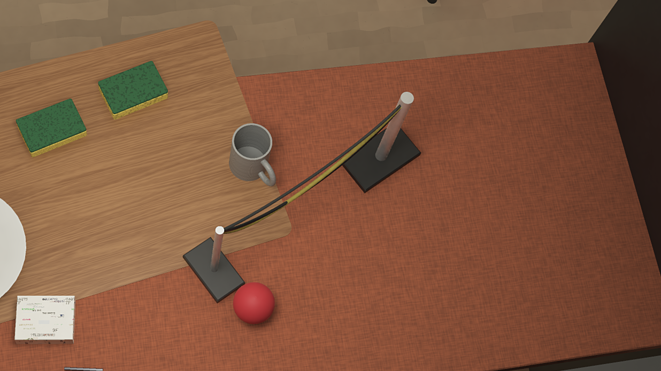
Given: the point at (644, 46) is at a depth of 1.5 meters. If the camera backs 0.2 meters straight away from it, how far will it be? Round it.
1.7 meters
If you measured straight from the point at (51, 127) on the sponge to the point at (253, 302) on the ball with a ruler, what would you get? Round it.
0.3 meters
